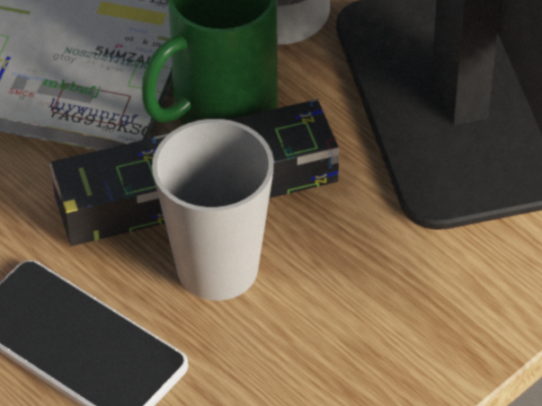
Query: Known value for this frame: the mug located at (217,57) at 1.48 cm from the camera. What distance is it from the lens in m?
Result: About 1.48m, going by the photo. Is 1.48 cm a typo?
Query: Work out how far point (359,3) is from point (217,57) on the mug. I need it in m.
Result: ~0.18m
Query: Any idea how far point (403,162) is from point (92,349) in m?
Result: ~0.26m
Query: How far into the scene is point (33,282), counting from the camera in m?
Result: ~1.46m
